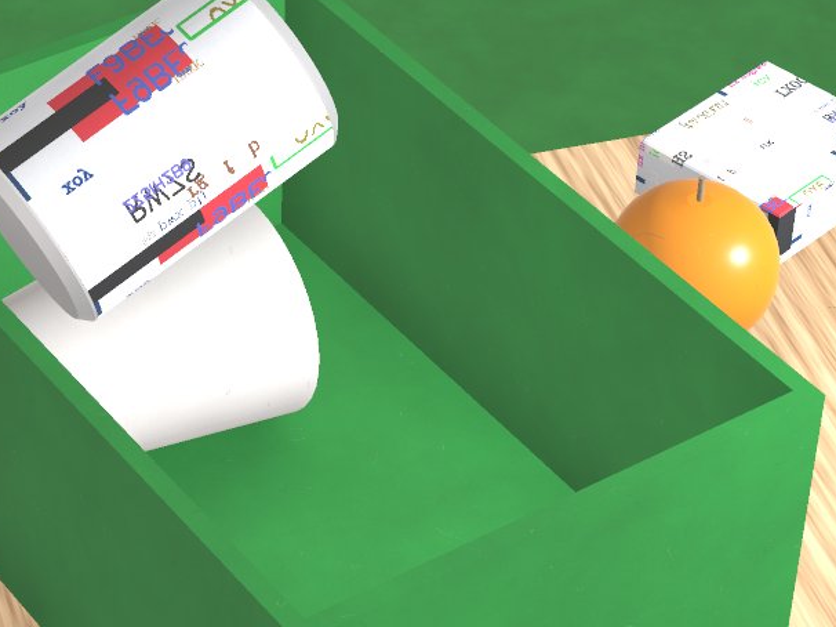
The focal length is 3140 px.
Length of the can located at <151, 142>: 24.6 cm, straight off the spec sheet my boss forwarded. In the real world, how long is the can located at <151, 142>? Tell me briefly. 24.6 cm.
